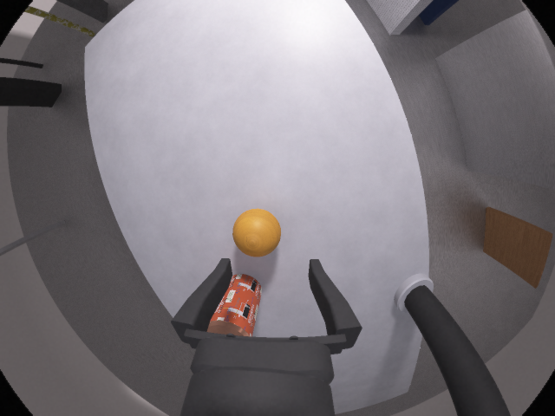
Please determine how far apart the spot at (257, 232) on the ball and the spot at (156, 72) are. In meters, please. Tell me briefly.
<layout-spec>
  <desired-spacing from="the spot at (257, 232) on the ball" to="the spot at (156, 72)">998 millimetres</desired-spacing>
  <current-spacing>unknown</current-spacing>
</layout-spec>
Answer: Just about 0.329 m.
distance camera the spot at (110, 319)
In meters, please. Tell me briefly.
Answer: Approximately 1.351 m.
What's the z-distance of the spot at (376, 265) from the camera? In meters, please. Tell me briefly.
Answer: 0.309 m, roughly.
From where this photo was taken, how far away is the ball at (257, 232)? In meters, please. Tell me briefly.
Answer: It's 0.239 m away.
